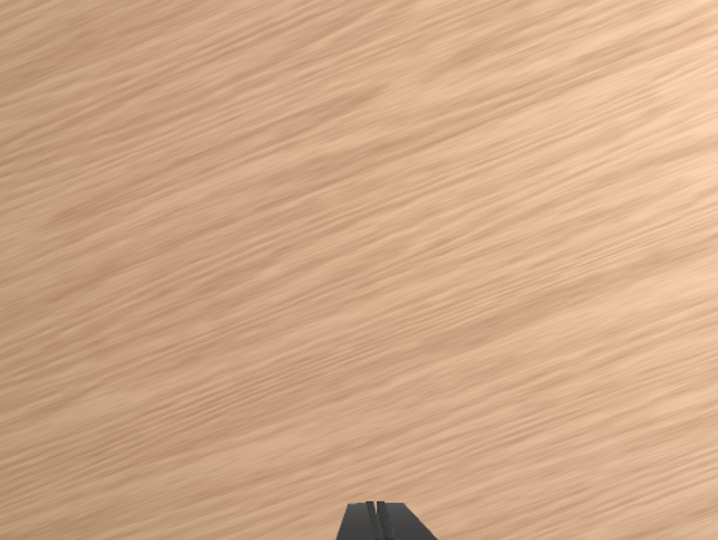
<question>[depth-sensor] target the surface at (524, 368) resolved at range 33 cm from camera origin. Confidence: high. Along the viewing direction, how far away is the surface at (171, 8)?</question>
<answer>31 cm</answer>
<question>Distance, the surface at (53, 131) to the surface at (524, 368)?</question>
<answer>27.9 cm</answer>
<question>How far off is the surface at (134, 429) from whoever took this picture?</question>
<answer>31.6 cm</answer>
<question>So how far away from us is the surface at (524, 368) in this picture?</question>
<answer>33 cm</answer>
